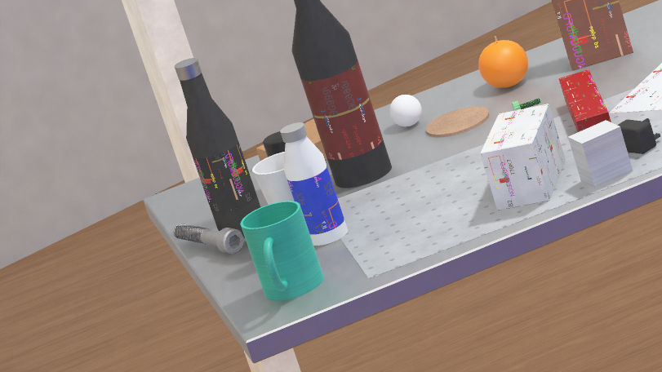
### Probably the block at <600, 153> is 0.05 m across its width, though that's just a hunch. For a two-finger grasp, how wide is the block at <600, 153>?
0.06 m

